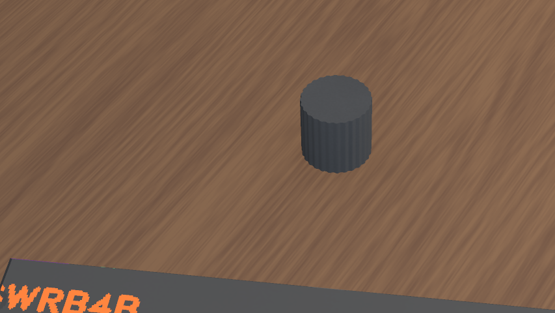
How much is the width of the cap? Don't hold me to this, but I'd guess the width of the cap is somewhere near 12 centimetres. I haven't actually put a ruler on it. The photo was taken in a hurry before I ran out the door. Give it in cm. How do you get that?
Depth ≈ 54.6 cm
Opposite edges: (300, 124), (371, 124)
Span in pixels = 371 - 300 = 71 px
Focal length ≈ 1490 px
True span = depth * span in pixels / focal length = 54.6 * 71 / 1490 = 2.6 cm
